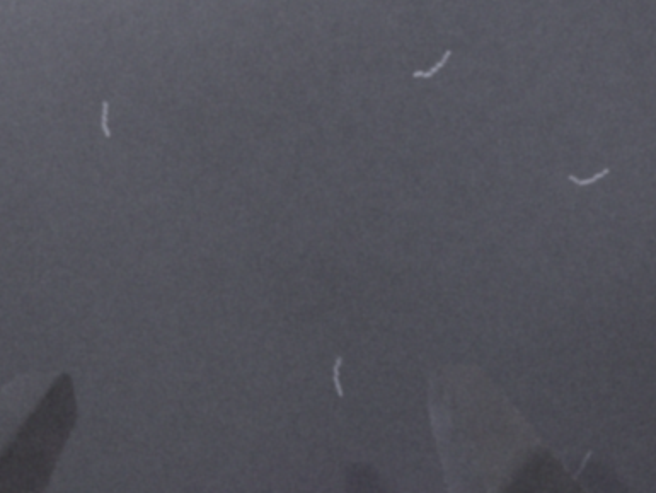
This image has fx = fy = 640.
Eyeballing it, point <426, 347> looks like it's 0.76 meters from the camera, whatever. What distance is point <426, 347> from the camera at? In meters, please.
0.189
